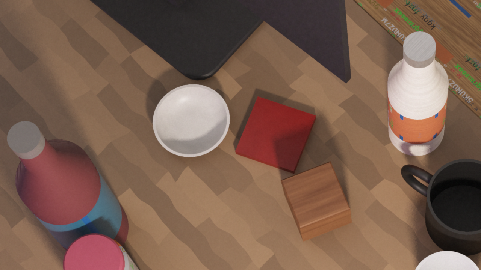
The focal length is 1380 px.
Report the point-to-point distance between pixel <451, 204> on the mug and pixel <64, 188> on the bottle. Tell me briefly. Roughly 0.42 m.
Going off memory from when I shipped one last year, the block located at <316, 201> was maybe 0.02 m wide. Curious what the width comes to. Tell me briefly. roughly 0.06 m
